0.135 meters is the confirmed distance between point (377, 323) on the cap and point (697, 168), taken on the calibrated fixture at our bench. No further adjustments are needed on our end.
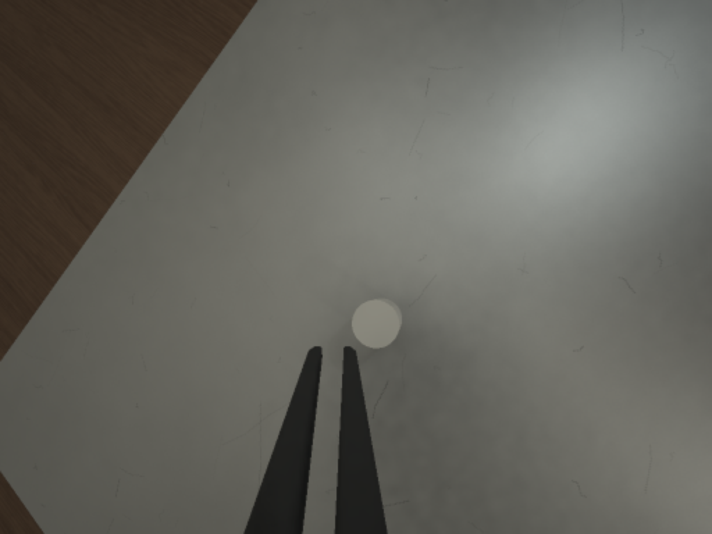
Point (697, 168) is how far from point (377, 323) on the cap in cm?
13.5cm.

